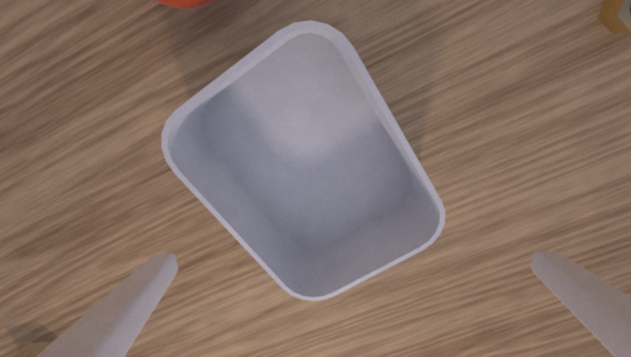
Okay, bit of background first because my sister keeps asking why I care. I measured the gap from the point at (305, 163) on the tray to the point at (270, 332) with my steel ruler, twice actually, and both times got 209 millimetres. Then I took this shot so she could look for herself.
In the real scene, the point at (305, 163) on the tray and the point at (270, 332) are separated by 209 millimetres, point to point.
